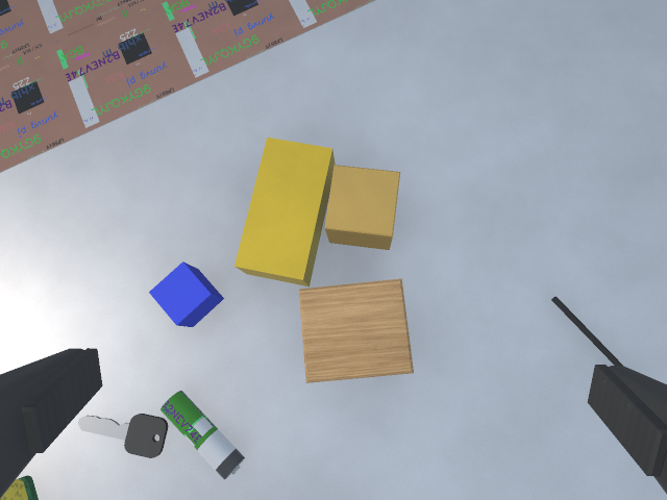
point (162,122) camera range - 29.6 cm
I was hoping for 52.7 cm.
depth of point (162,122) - 29.6 cm
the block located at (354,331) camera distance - 20.1 cm
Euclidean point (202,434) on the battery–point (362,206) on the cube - 14.3 cm
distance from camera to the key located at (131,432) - 25.5 cm
